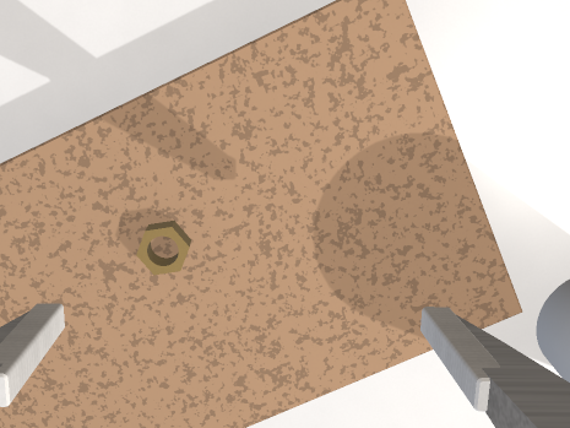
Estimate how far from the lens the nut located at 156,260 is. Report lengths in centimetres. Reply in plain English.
About 19.7cm.
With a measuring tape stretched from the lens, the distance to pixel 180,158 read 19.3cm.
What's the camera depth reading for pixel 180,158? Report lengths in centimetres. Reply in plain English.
The camera is 19.3cm from pixel 180,158.
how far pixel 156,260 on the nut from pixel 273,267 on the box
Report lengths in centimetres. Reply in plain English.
4.2cm
